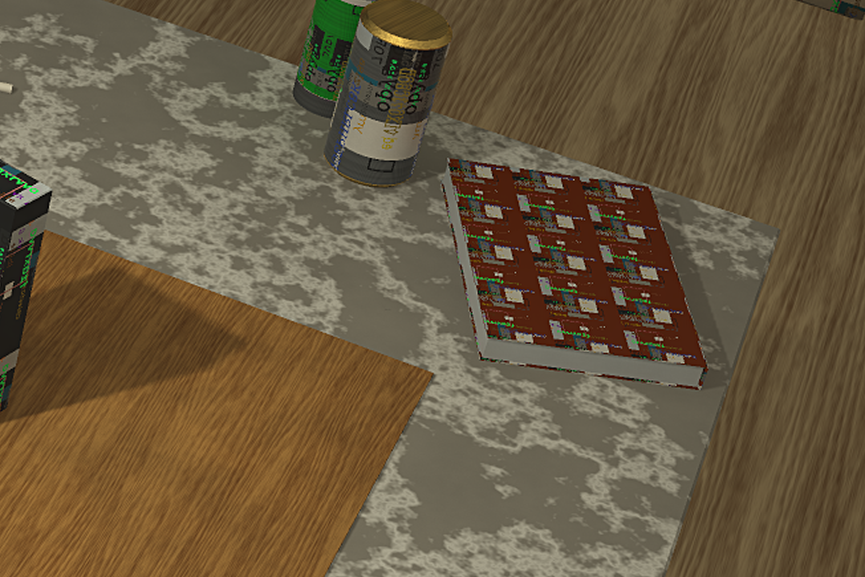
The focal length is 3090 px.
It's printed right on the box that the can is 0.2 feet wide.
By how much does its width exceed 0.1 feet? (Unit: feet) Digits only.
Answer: 0.1
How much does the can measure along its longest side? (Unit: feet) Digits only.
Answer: 0.4
